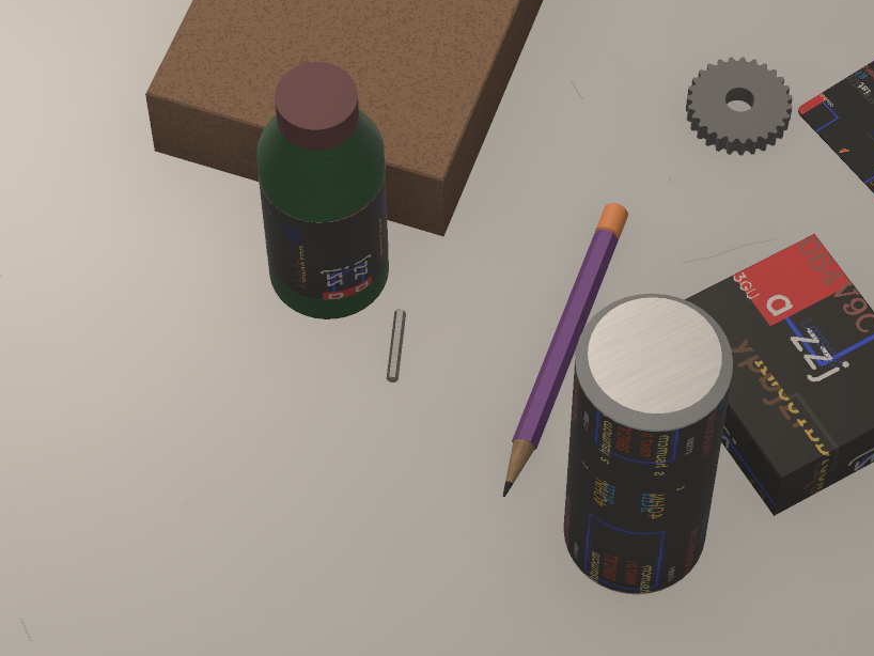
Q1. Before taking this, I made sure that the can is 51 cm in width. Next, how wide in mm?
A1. It looks closer to 51 millimeters, so I'd double-check that 51 cm.

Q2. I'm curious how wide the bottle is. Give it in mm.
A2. 46 millimeters

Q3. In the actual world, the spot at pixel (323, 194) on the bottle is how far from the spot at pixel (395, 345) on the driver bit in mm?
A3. 87 millimeters

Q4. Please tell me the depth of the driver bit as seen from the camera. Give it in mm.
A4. 1095 millimeters

